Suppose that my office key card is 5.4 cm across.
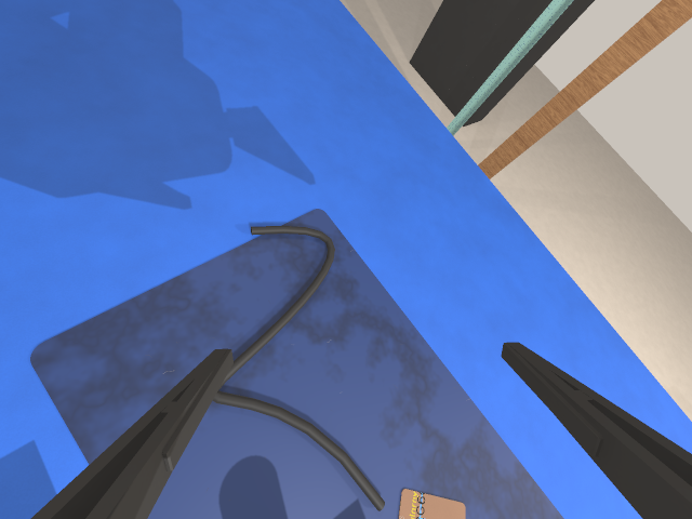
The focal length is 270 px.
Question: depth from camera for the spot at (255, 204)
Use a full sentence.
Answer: The z-distance from the camera to the spot at (255, 204) is 23.8 cm.

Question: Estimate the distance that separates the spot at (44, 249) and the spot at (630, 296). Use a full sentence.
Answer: The distance from the spot at (44, 249) to the spot at (630, 296) is 296.9 cm.

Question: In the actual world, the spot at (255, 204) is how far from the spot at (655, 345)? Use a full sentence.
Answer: The direct distance between the spot at (255, 204) and the spot at (655, 345) works out to 284.2 cm.

